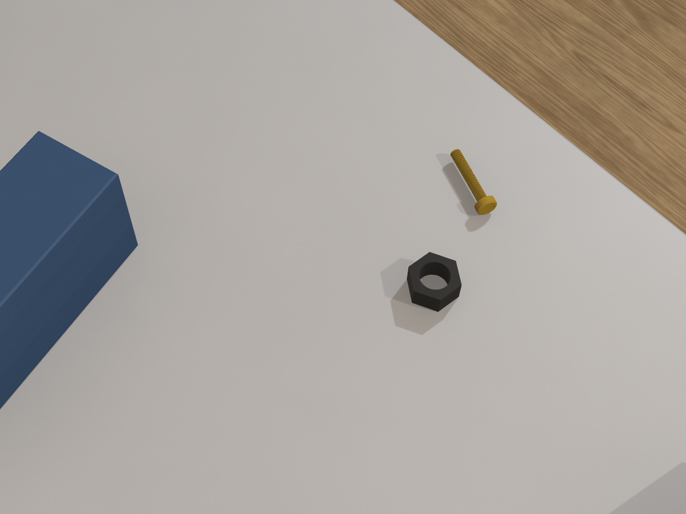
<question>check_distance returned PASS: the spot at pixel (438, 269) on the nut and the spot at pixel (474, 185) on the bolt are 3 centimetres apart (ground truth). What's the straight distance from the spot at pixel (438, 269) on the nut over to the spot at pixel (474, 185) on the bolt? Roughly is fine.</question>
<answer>3 centimetres</answer>
